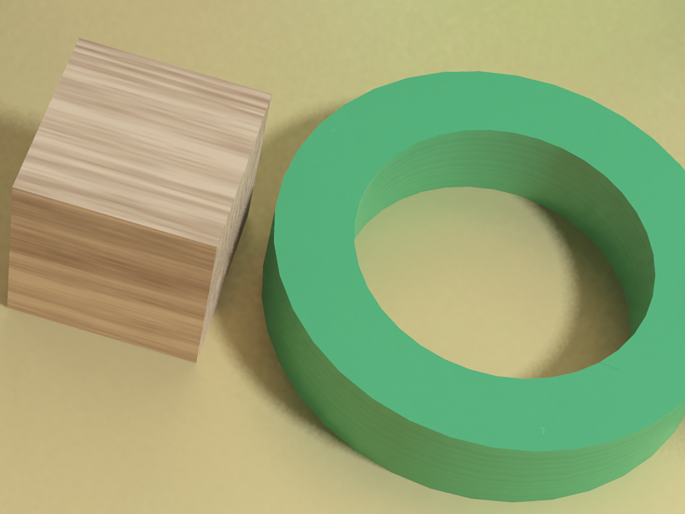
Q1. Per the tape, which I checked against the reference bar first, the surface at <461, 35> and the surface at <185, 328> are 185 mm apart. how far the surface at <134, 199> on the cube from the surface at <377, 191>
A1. about 108 mm

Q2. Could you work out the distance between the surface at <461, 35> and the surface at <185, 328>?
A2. 185 mm

